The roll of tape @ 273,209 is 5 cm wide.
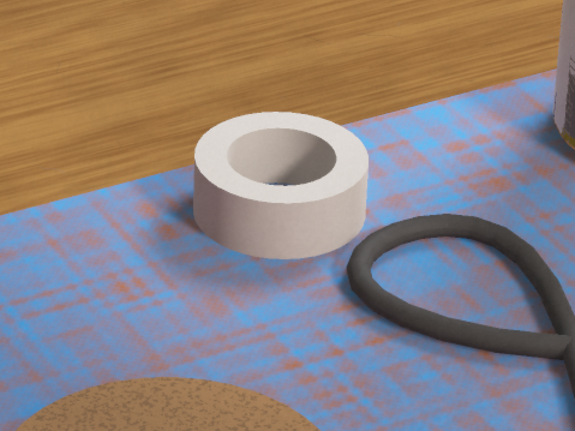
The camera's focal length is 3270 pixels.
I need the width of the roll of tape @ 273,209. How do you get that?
True span = 5.0 cm (your figure)
There's nothing to calculate: the width is 5.0 cm.
